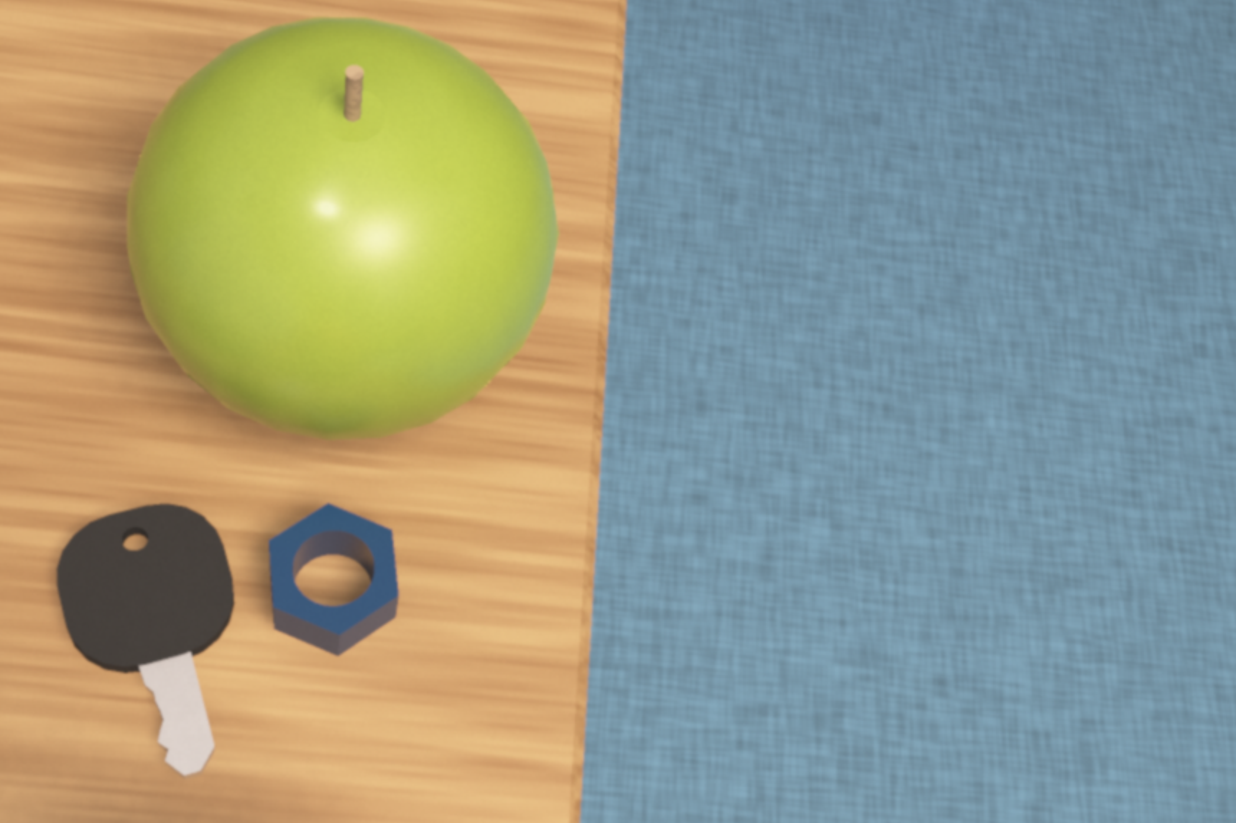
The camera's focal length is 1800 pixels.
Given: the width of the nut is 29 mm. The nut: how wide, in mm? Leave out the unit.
29
